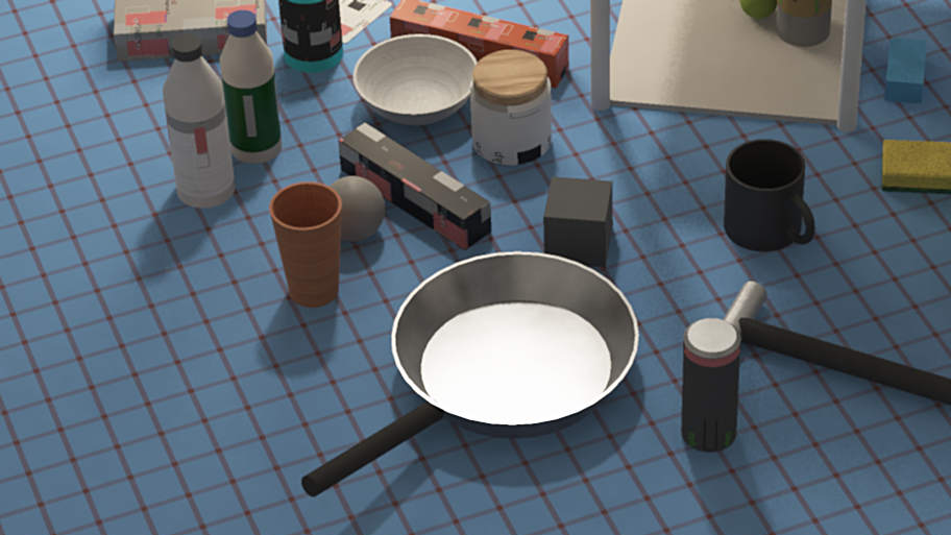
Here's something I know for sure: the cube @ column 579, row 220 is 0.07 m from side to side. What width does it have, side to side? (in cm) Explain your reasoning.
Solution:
Real size ≈ 7.0 cm (given)
So the width is 7.0 cm.
